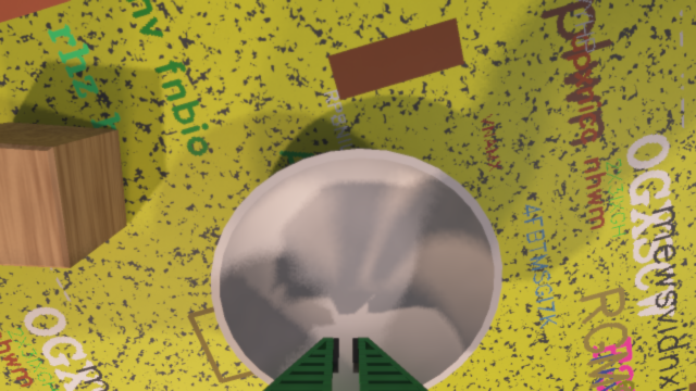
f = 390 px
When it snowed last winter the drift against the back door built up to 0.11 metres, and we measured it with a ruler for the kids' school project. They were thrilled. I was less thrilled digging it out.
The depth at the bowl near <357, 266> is 0.17 metres.
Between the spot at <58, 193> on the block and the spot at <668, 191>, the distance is 0.23 metres.
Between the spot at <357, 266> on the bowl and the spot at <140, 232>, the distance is 0.09 metres.
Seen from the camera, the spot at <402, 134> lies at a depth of 0.16 metres.
